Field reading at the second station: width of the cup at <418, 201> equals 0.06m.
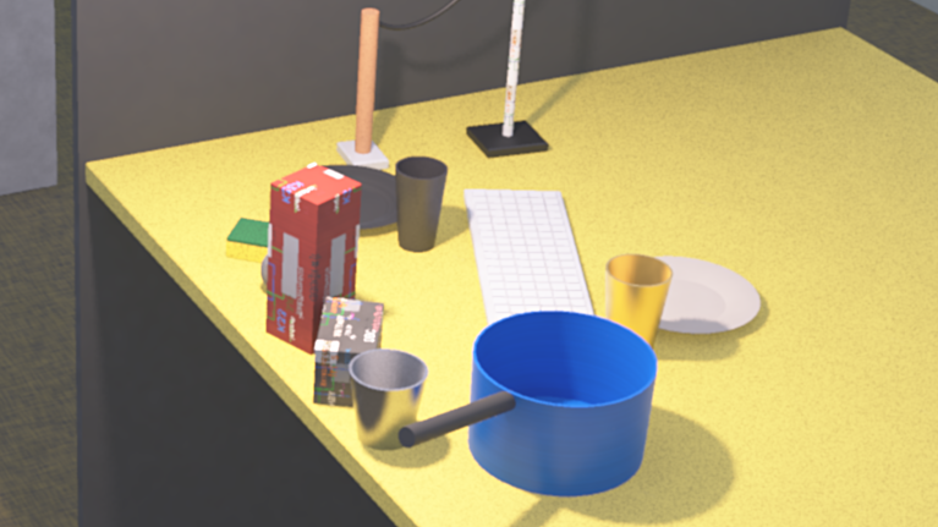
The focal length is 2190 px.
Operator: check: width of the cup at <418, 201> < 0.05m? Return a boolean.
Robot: False
